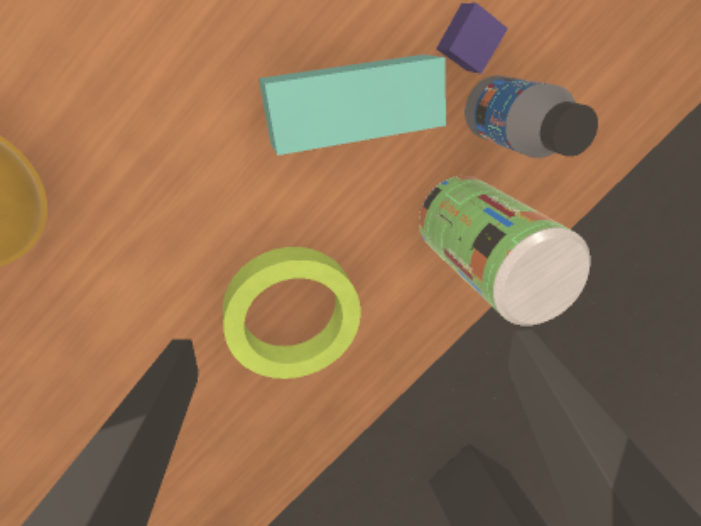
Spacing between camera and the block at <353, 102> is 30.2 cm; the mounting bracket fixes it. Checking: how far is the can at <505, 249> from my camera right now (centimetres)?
About 28.3 cm.

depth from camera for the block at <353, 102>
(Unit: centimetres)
30.2 cm.

